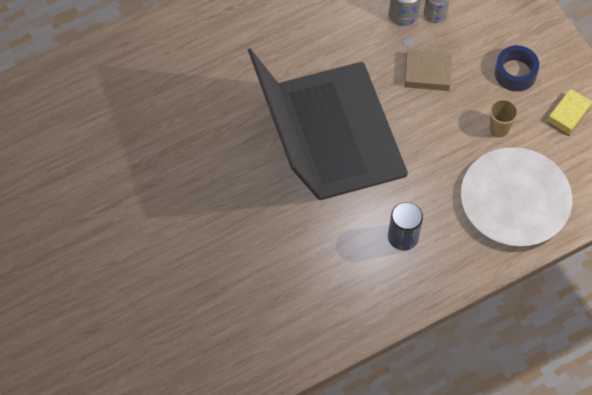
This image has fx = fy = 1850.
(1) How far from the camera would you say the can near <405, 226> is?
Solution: 423 cm or so.
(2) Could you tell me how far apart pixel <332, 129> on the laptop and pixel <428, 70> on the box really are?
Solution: My estimate is 28 cm.
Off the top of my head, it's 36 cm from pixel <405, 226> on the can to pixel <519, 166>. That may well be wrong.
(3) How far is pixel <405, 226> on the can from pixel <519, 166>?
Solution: Close to 38 cm.
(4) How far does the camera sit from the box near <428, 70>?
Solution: It's 452 cm away.
